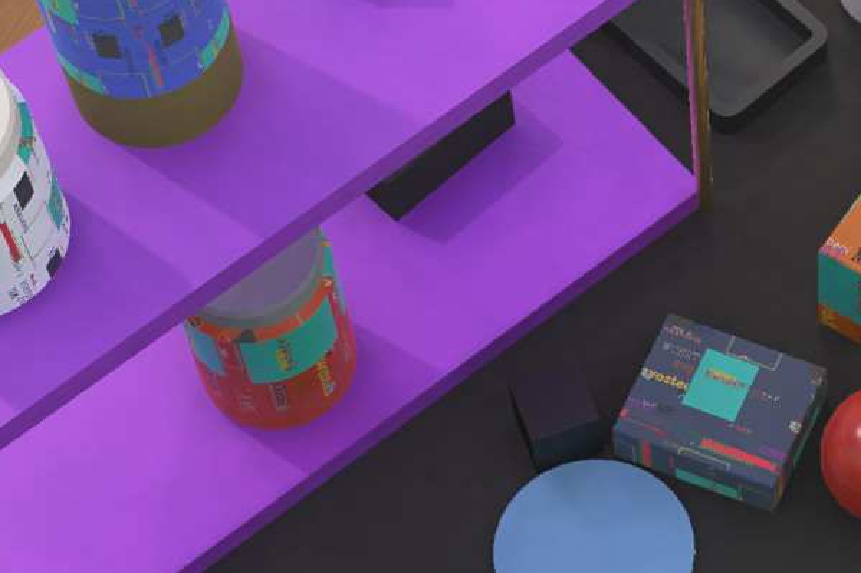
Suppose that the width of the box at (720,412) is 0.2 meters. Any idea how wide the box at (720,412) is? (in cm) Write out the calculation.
Physical span ≈ 20.0 cm (your figure)
No estimate is needed, so the answer is 20.0 cm.
